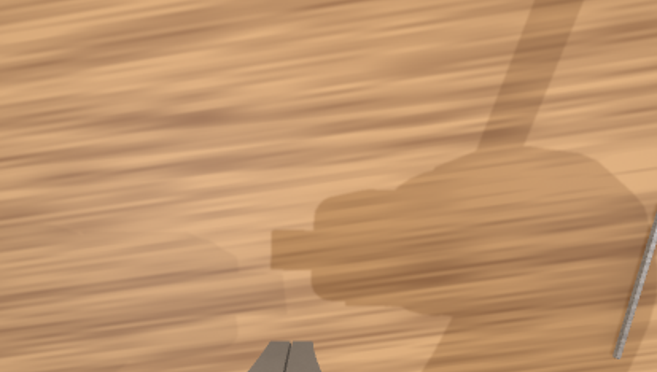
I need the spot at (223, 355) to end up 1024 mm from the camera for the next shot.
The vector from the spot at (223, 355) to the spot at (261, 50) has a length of 120 mm.
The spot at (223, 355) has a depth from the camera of 250 mm.
